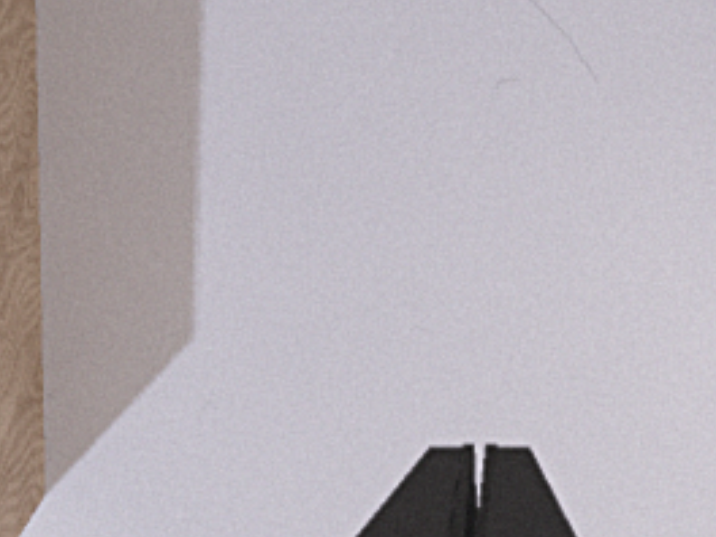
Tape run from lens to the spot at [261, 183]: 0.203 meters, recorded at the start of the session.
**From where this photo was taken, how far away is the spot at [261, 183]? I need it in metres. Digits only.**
0.203

